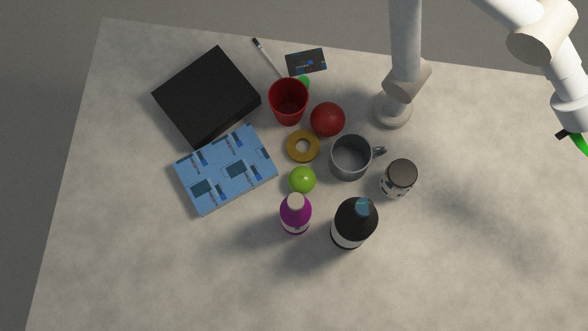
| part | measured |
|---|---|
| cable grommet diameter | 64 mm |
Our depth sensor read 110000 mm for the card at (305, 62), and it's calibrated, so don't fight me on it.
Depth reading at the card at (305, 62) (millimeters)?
About 1329 mm, going by the photo. Is 110000 mm a typo?
